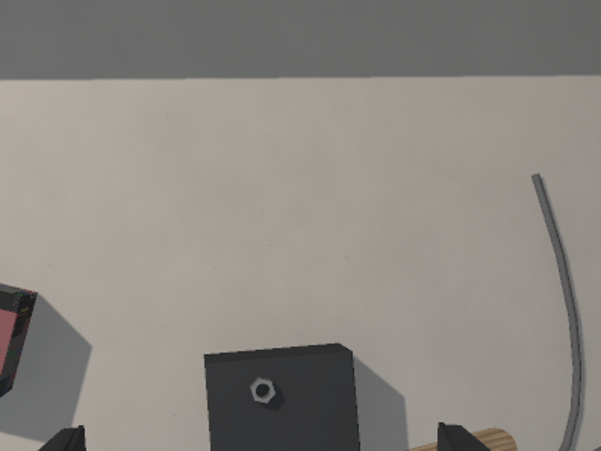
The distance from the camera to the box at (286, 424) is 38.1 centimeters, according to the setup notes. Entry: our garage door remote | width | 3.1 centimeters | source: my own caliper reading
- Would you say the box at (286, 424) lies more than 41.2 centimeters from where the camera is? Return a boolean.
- false
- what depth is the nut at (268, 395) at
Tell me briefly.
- 37.5 centimeters.
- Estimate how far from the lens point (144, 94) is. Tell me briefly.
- Depth: 41.3 centimeters.
